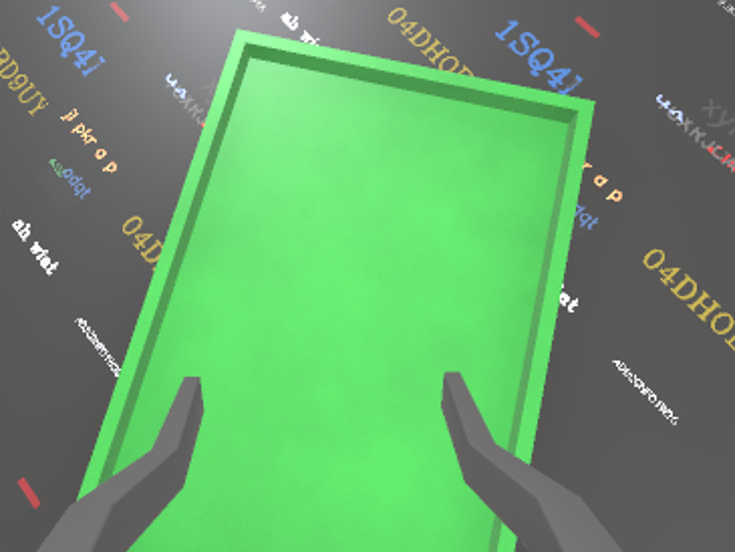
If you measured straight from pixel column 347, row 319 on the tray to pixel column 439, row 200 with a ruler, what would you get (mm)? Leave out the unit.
68
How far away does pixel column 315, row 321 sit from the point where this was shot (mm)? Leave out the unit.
247
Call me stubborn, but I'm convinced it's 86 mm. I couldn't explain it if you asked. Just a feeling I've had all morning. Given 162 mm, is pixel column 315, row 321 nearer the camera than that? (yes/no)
No
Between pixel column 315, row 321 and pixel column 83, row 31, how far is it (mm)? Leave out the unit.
192
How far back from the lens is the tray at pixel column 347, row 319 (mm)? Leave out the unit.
248
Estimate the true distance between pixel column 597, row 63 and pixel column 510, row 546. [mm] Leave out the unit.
216
